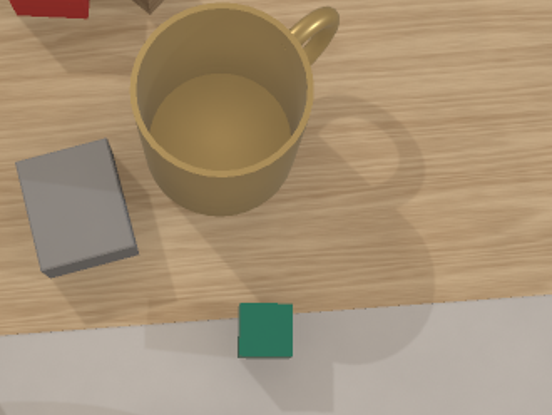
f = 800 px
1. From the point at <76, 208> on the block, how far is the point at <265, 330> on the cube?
Around 117mm
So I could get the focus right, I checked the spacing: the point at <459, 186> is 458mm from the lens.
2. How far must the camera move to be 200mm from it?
258mm
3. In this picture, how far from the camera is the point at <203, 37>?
Around 411mm
